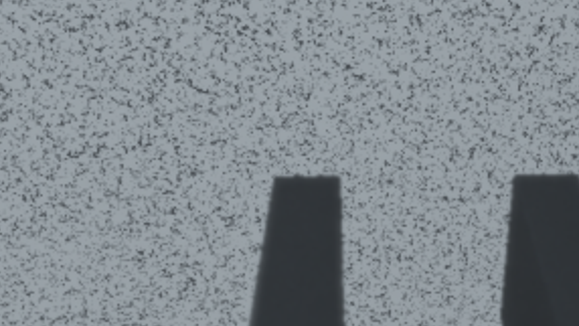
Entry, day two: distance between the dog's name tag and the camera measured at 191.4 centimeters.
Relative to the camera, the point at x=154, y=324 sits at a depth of 39.2 centimeters.
